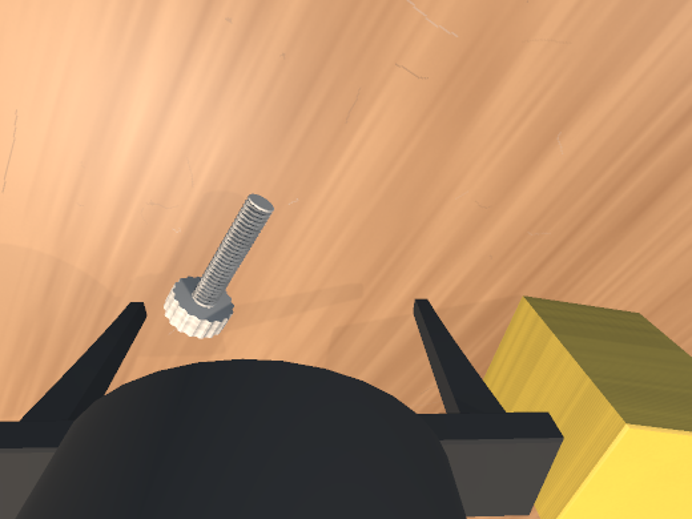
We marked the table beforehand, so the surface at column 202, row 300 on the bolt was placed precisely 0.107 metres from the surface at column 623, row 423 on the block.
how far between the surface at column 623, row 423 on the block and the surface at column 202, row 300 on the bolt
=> 0.107 metres.
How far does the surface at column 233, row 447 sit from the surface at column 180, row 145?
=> 0.087 metres.
